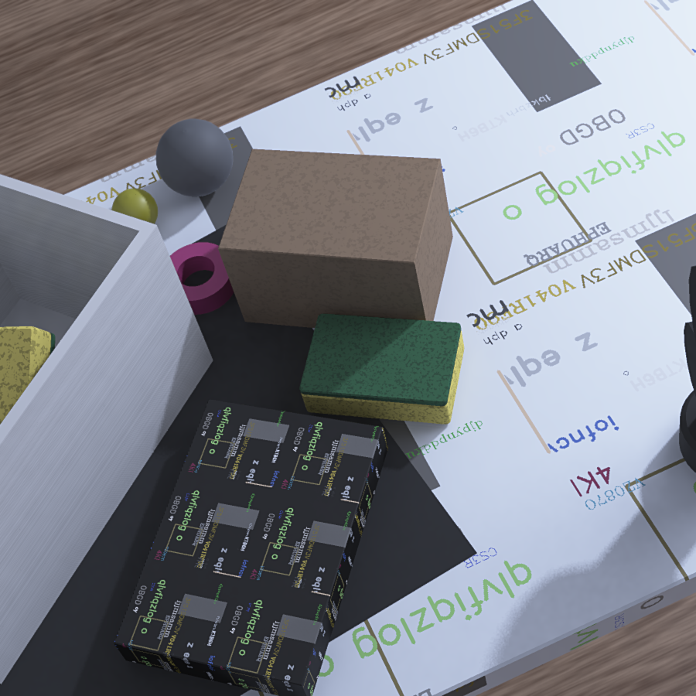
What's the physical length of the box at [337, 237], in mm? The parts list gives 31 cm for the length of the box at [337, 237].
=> 310 millimeters
